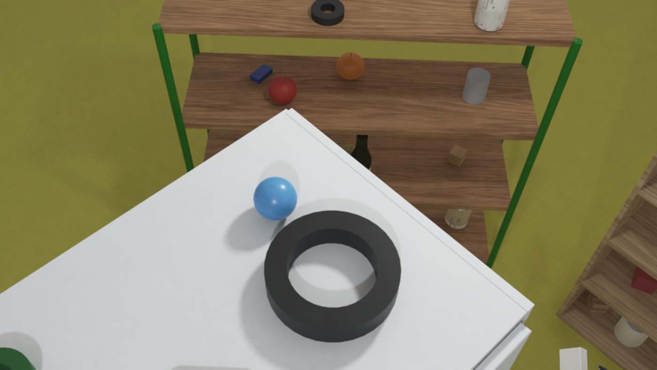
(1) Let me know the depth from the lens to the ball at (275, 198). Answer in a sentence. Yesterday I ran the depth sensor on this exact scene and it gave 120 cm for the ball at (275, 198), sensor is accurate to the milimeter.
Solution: The depth is 120 cm.
